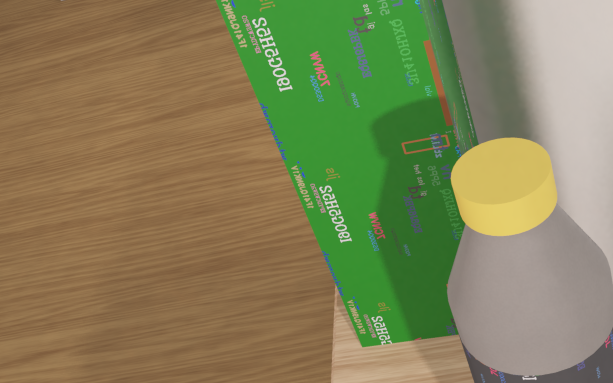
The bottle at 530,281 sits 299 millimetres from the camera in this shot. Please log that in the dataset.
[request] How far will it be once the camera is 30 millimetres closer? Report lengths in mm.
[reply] That comes to 269 millimetres.
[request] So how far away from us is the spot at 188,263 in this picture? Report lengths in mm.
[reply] It's 1671 millimetres away.
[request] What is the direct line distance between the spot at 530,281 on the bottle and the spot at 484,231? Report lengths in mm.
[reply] I get 22 millimetres.
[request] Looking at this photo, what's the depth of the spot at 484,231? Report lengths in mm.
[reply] 295 millimetres from the camera.
